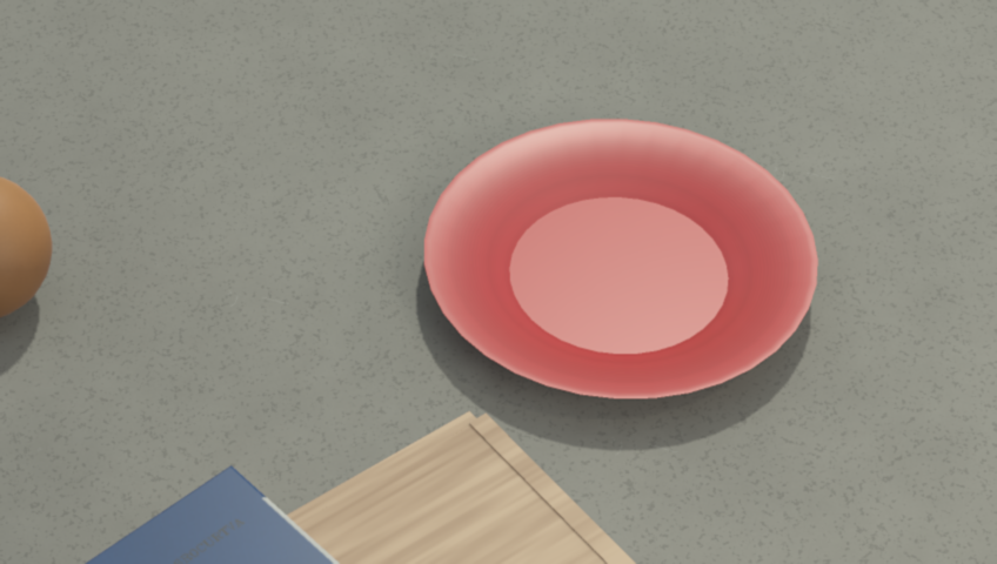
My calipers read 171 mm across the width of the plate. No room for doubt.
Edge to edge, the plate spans 171 mm.
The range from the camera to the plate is 1005 mm.
